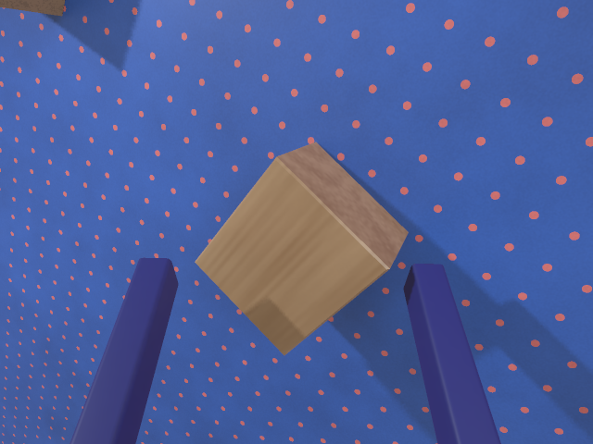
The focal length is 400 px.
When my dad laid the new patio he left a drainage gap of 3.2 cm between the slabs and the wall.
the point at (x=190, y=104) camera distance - 16.5 cm
